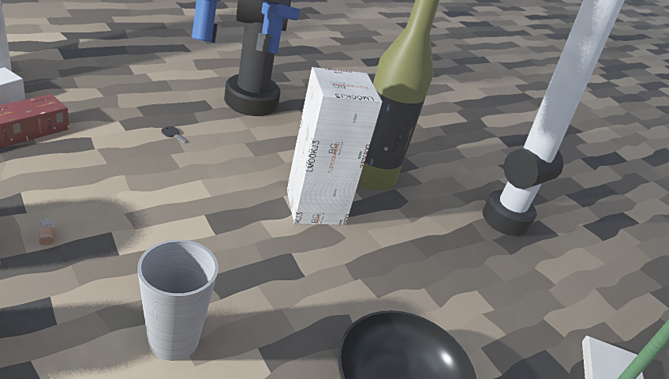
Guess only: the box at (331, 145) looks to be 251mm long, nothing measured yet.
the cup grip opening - 61mm
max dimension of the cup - 115mm
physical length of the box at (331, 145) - 203mm
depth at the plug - 615mm
